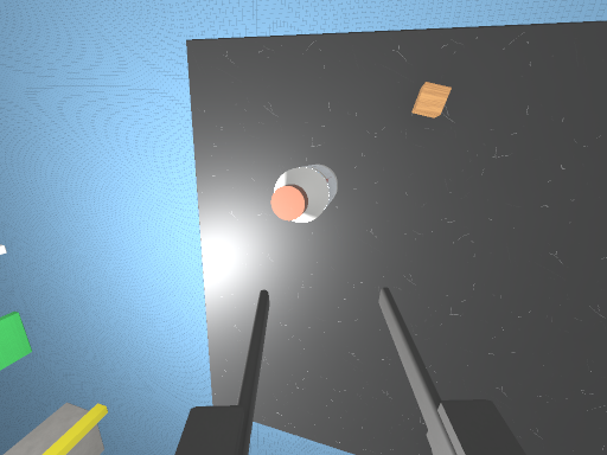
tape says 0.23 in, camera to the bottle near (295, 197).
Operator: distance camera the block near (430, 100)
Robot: 9.8 in.
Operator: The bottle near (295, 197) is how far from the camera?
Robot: About 8 in, going by the photo. Is 0.23 in a typo?
